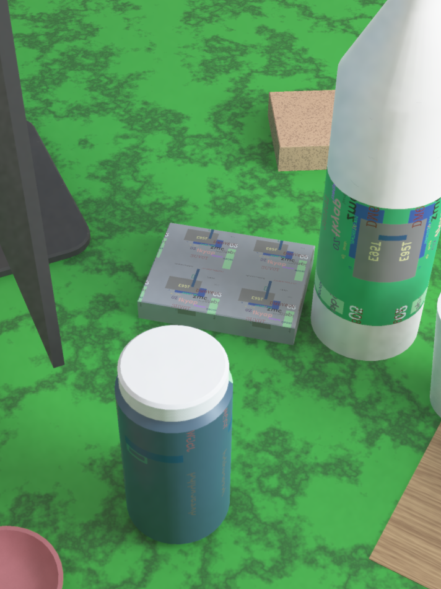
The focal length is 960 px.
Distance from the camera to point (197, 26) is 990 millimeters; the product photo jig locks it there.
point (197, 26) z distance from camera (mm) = 990
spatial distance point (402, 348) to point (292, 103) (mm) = 277
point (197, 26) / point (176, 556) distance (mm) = 606
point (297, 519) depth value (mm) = 578
